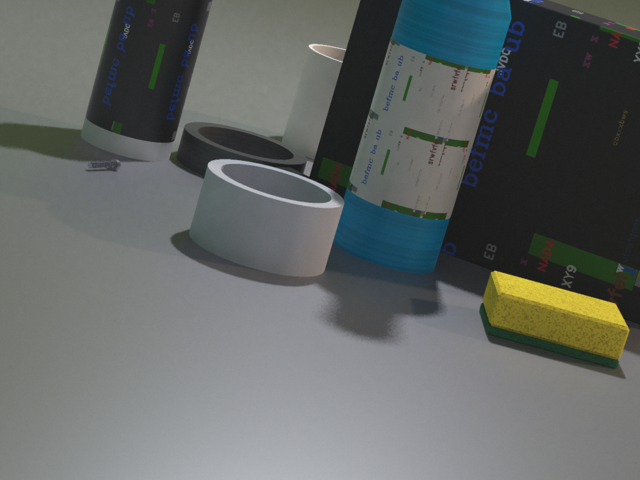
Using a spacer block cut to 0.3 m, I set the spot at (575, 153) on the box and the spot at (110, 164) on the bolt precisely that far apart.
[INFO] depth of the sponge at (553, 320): 1.21 m
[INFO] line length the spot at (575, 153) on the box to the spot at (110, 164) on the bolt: 0.3 m
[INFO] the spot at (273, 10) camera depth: 2.25 m
